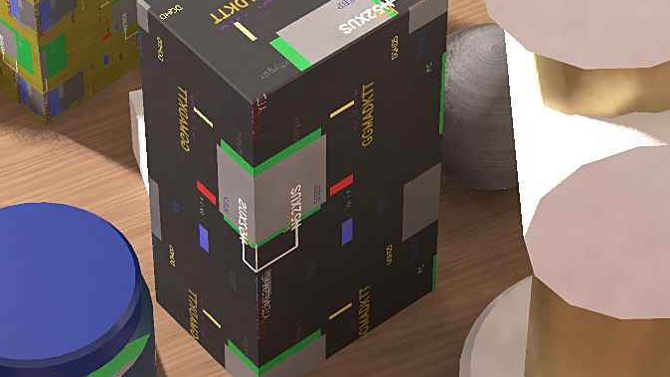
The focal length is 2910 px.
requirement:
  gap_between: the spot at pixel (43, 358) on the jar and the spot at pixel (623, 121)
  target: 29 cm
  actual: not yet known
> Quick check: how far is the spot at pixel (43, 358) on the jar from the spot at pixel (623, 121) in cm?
About 21.3 cm, straight-line.
